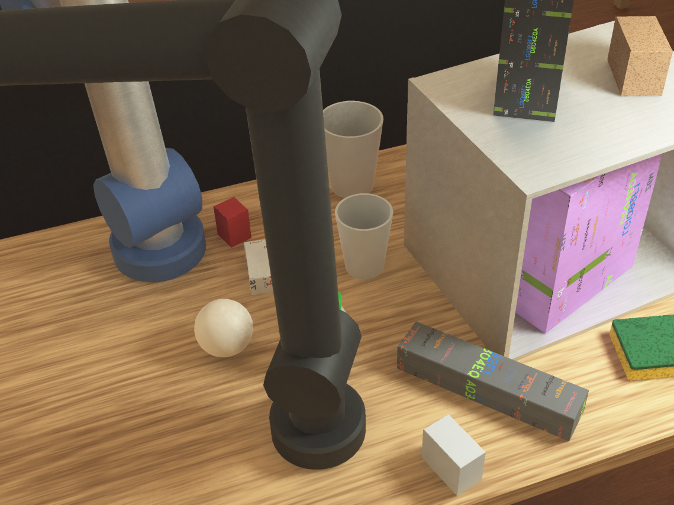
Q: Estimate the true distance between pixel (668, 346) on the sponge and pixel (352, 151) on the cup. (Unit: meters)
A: Approximately 0.461 m.
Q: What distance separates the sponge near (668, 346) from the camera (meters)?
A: Approximately 1.017 m.
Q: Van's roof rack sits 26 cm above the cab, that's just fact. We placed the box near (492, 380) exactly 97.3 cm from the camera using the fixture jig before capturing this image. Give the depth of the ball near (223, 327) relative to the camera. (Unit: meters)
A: Approximately 1.015 m.
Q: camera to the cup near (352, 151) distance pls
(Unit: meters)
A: Approximately 1.199 m.
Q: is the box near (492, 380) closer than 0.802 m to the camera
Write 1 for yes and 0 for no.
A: 0
